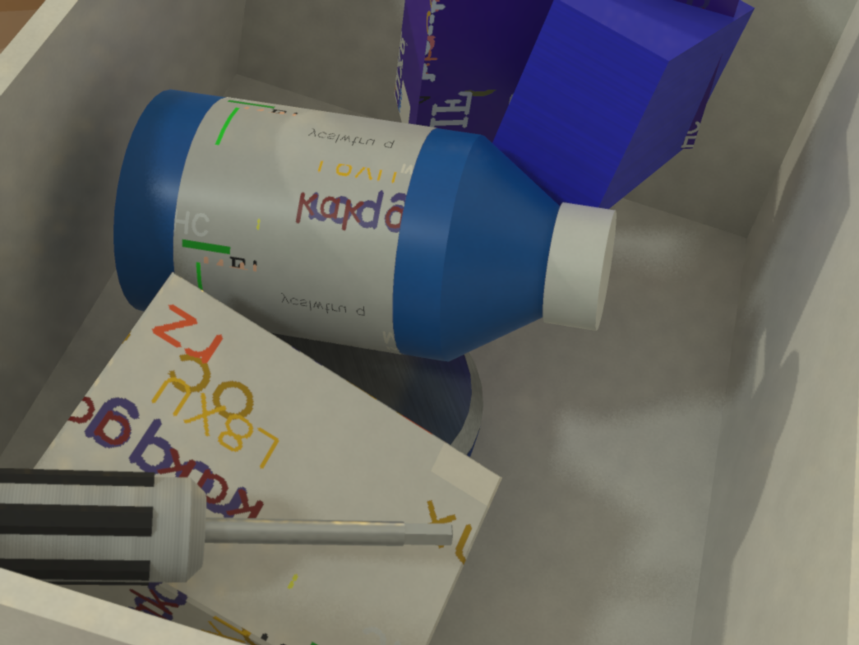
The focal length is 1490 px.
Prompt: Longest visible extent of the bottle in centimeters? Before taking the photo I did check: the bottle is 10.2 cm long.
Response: 10.2 cm.

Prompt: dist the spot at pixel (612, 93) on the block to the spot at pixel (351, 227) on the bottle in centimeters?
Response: About 6.4 cm.

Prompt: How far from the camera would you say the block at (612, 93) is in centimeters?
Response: About 31.7 cm.

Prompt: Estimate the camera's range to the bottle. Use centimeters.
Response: About 29.9 cm.

